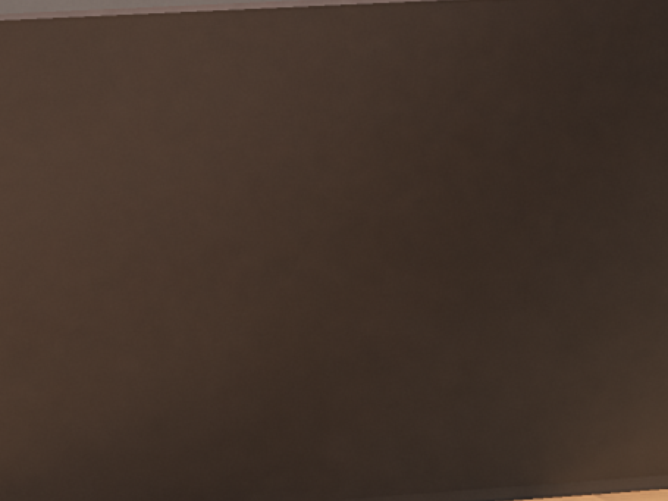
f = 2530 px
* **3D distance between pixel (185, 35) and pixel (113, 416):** 151 mm
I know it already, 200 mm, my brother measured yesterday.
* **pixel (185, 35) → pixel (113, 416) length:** 200 mm
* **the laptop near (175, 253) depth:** 833 mm
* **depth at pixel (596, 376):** 923 mm
